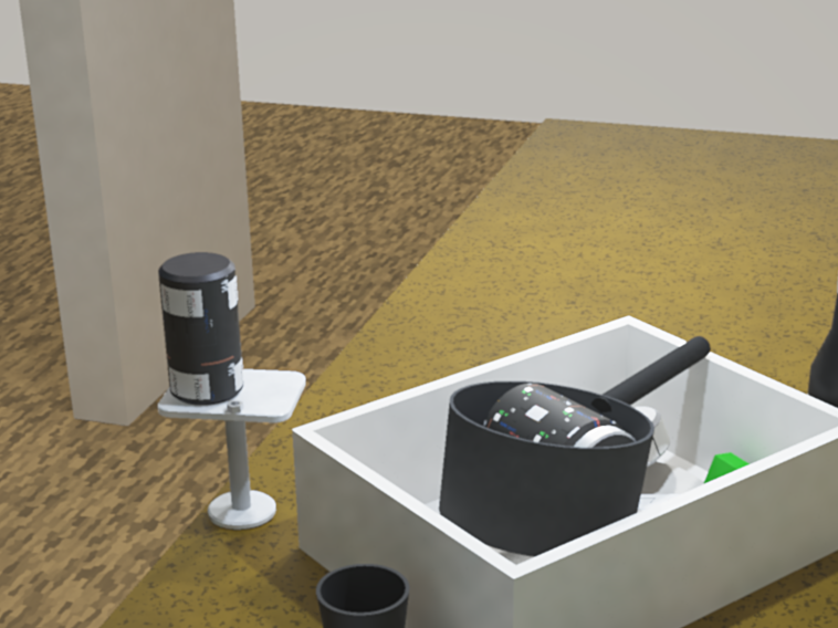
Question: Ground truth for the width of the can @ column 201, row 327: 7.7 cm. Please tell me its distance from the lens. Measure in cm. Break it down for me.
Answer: True size = 7.7 cm (your figure)
Edges: (164, 331), (239, 325)
Apparent size = sqrt((239 - 164)^2 + (331 - 325)^2) = 75 px
Focal length: about 1530 px
Depth = focal length * true size / apparent size = 1530 * 7.7 / 75 = 157.1 cm
